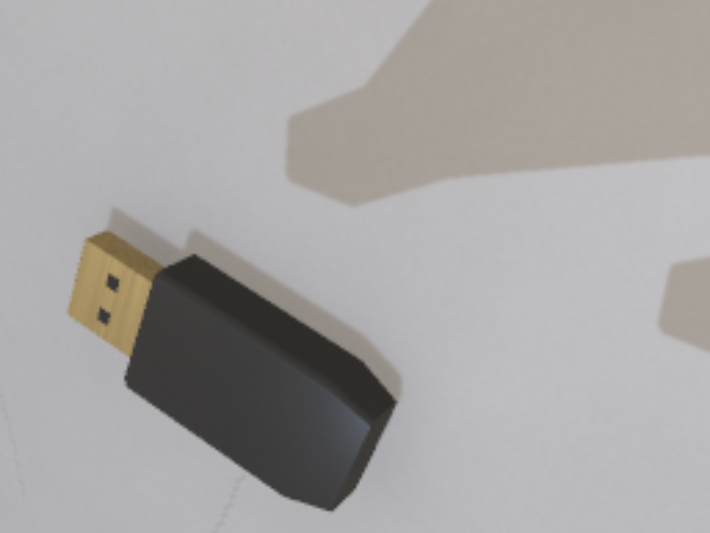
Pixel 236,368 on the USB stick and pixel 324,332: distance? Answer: I'd say 11 millimetres.
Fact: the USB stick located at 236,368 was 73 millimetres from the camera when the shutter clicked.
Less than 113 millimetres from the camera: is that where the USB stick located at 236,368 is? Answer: yes
